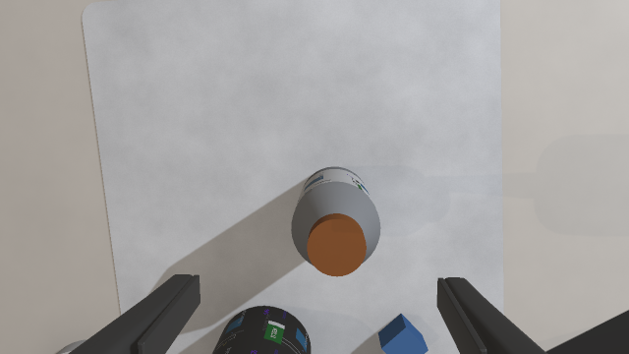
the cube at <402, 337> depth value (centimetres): 34.7
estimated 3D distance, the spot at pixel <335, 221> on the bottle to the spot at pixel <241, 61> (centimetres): 17.1
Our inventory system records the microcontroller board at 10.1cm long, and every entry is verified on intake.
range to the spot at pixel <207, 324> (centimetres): 37.8
